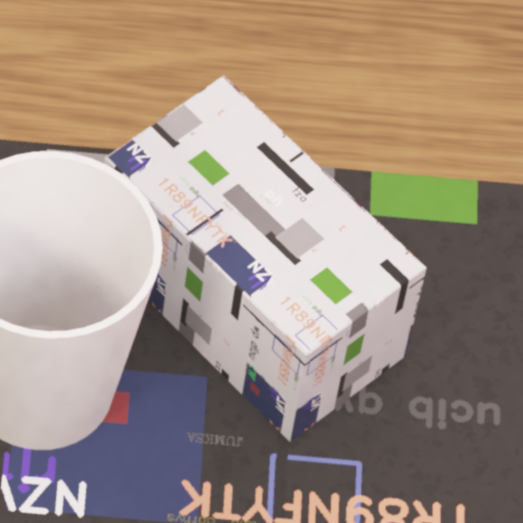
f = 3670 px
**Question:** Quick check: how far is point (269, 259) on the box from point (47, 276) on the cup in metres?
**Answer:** Around 0.1 meters, point to point.

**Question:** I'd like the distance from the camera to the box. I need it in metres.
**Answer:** Somewhere near 1.52 meters.

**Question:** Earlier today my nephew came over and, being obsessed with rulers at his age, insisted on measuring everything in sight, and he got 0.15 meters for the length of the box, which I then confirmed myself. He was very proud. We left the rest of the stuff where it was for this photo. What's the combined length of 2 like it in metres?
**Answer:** Going by the figure you gave, it's 0.3 meters.

